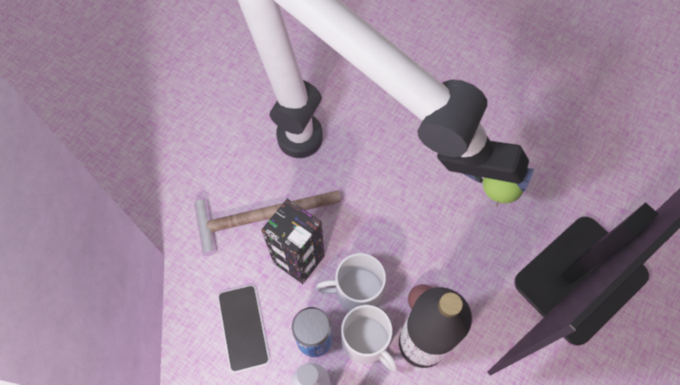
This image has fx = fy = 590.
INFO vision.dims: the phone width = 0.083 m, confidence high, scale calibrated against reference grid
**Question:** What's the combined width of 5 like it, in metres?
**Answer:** That would be 0.415 m.

